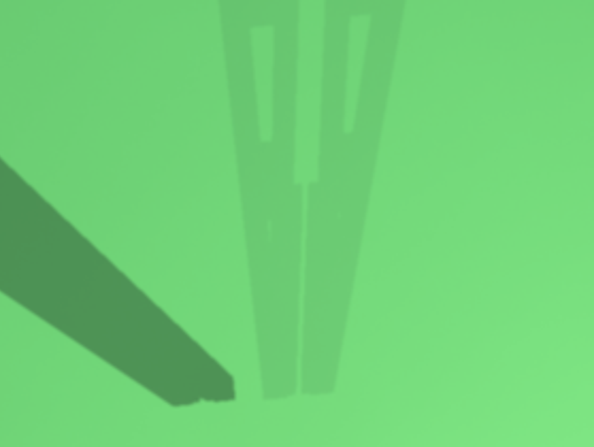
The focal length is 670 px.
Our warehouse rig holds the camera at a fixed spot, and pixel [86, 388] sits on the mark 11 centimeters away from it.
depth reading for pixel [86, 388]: 11 centimeters
